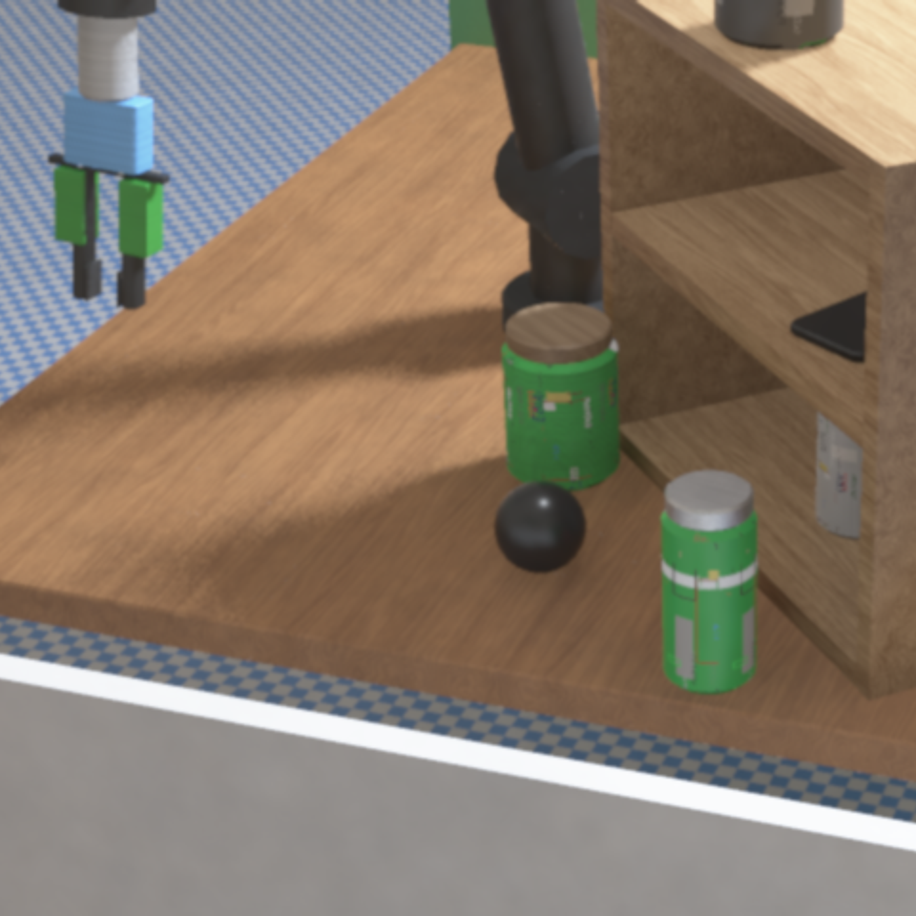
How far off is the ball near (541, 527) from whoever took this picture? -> 1.74 m.
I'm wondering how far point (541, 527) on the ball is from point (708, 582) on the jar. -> 0.19 m.
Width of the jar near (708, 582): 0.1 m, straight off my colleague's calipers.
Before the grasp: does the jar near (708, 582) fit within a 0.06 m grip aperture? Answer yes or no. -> No.
